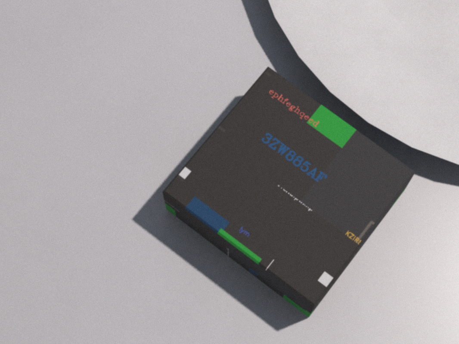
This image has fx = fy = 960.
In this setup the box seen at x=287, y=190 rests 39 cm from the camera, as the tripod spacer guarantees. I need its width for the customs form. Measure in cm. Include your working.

Depth = 39.0 cm (your figure)
Opposite edges: (212, 132), (362, 245)
Apparent size = sqrt((362 - 212)^2 + (245 - 132)^2) = 188 px
Physical size = depth * apparent size / focal length = 39.0 * 188 / 960 = 7.6 cm
